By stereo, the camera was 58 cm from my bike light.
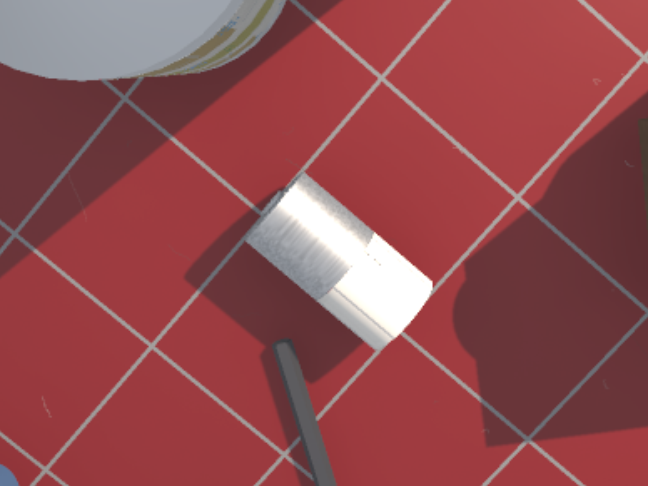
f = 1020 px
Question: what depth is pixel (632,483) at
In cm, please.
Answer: 31.8 cm.

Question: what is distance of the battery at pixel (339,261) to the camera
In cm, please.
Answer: 28.1 cm.

